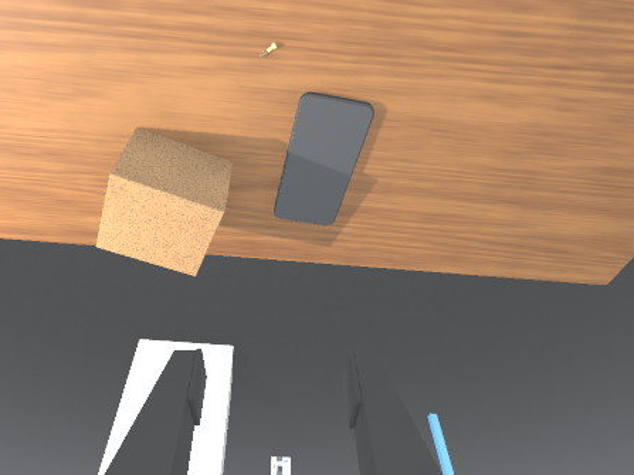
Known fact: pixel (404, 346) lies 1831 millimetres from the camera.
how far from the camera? 1831 millimetres
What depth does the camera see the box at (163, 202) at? 319 millimetres
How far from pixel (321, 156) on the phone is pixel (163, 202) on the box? 151 millimetres
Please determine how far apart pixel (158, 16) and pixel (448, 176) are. 299 millimetres
